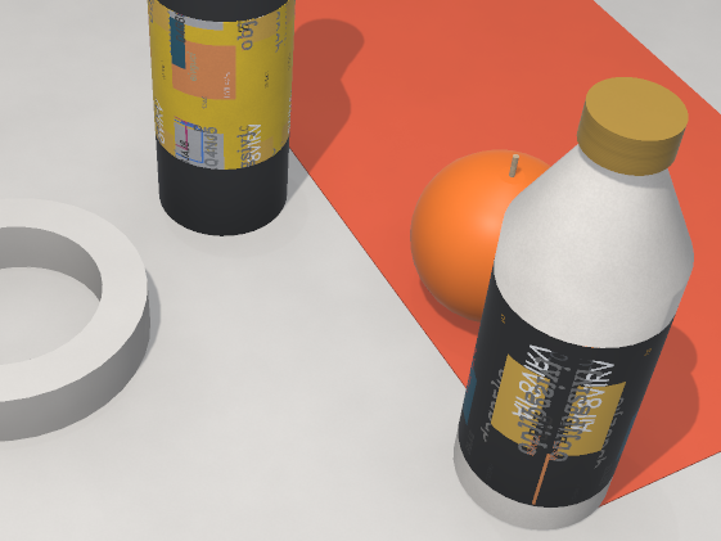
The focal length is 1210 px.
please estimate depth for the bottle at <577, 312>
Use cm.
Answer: about 37 cm
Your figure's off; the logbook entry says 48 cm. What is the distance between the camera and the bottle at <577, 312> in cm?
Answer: 48 cm
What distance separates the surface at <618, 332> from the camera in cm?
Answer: about 49 cm
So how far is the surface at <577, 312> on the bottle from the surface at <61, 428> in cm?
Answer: about 28 cm
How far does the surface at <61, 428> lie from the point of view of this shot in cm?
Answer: about 61 cm
